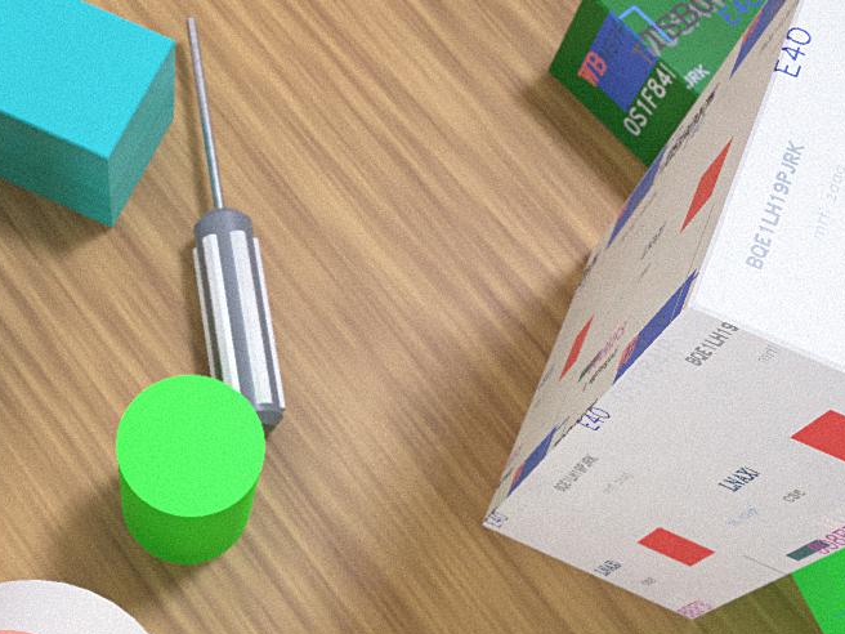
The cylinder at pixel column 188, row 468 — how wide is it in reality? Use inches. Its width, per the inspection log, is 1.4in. 1.4in
